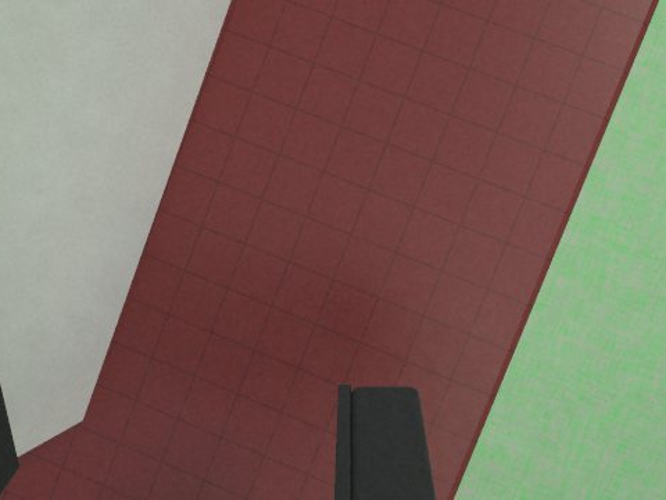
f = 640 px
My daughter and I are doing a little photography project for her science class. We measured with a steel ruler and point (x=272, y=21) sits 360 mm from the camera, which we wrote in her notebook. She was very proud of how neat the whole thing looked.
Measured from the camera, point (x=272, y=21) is 360 mm away.
